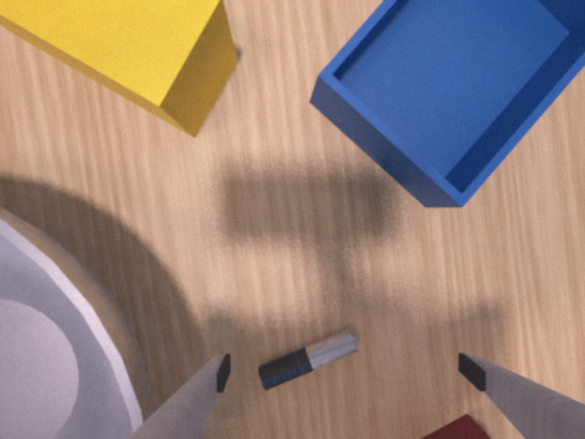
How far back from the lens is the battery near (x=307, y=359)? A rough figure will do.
Approximately 0.14 meters

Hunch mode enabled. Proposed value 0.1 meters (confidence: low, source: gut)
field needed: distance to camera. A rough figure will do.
Approximately 0.14 meters

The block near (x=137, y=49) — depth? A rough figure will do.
Approximately 0.1 meters

